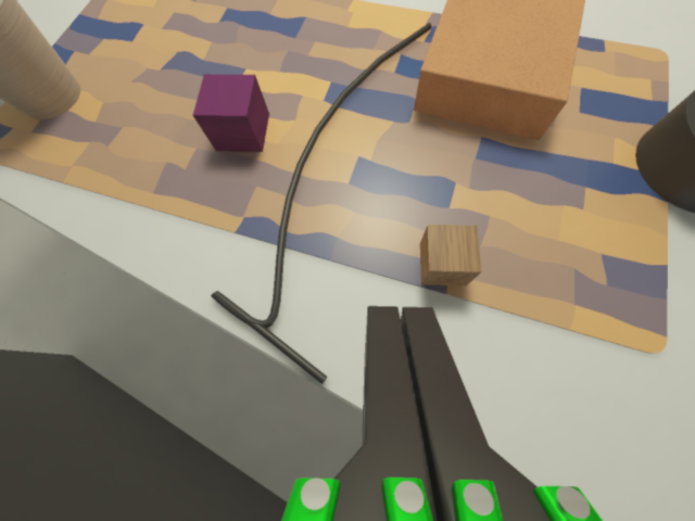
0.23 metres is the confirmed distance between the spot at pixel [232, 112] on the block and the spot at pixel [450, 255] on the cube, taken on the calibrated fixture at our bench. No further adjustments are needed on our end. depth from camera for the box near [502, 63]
That's 0.301 metres.
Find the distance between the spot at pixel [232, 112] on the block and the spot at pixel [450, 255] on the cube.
0.23 metres
